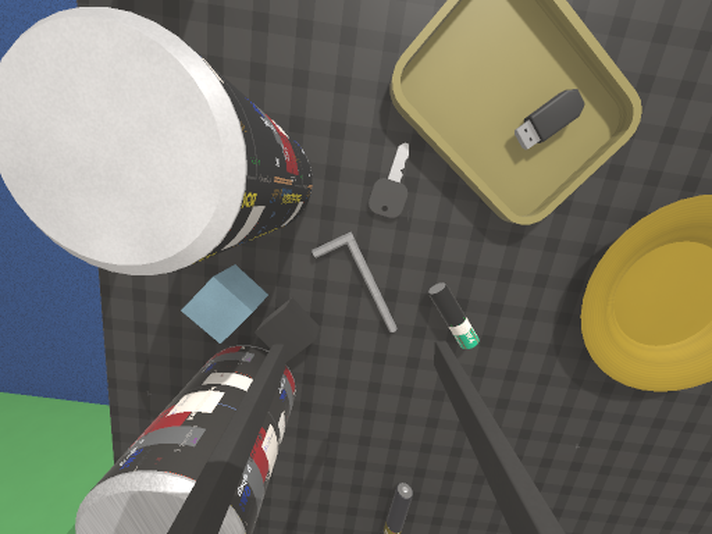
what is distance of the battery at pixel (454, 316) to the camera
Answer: 197mm
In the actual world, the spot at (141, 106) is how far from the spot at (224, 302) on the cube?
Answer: 127mm
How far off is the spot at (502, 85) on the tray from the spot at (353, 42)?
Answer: 93mm
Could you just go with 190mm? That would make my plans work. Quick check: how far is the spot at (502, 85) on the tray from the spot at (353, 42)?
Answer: 93mm
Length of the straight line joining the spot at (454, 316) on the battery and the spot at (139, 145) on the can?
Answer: 187mm
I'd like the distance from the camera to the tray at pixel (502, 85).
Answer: 173mm
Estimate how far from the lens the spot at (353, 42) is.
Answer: 170mm
